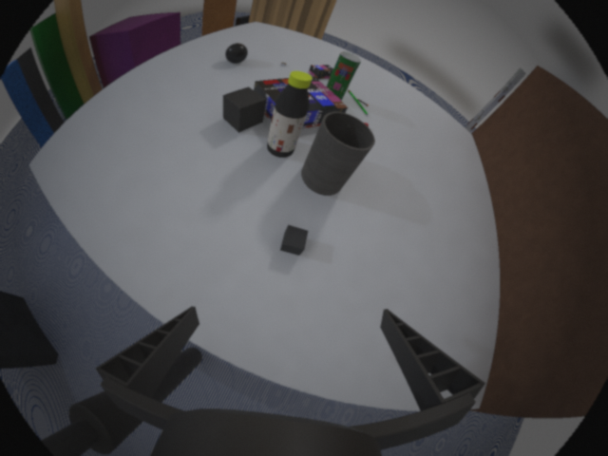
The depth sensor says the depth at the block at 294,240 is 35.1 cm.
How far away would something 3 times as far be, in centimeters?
105.3 cm
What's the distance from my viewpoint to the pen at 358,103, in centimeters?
Approx. 65.5 cm
